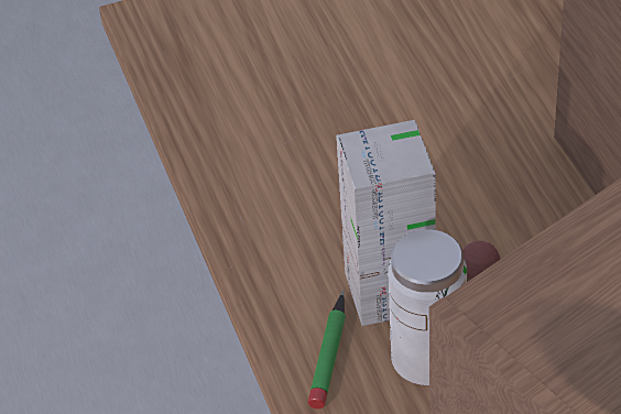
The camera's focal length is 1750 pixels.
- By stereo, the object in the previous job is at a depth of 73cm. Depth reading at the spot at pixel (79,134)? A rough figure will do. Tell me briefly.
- Around 293cm.
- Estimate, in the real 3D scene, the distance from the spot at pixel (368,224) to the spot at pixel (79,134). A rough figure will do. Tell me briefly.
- Roughly 144cm.
